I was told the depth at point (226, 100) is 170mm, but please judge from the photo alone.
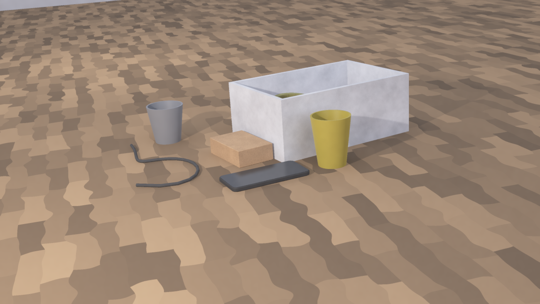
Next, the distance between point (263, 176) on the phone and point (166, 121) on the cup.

~309mm

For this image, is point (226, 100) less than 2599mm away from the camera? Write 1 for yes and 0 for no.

1

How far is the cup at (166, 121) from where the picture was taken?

~1411mm

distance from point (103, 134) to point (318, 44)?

~1118mm

